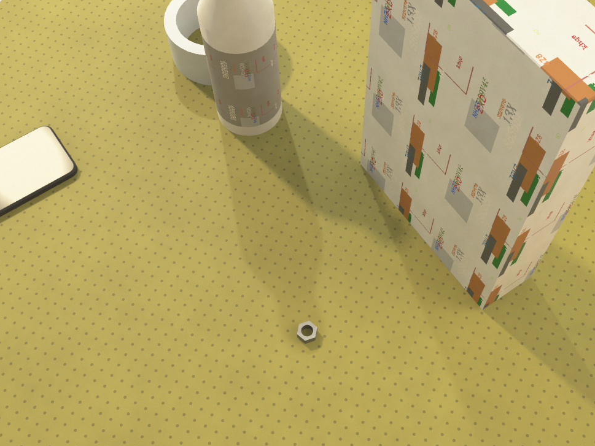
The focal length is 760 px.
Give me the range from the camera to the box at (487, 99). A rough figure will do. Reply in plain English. In camera coordinates, the box at (487, 99) has a depth of 49 cm.
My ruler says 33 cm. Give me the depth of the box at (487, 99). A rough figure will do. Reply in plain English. In camera coordinates, the box at (487, 99) has a depth of 33 cm.
